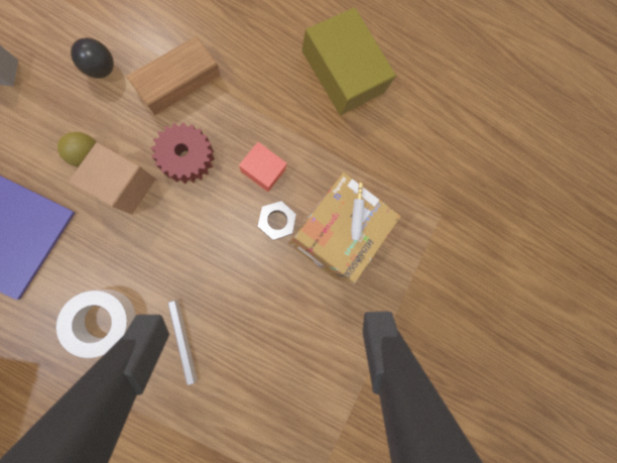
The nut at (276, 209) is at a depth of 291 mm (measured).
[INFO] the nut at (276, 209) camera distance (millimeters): 291
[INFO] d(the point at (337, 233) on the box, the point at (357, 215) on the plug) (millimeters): 21
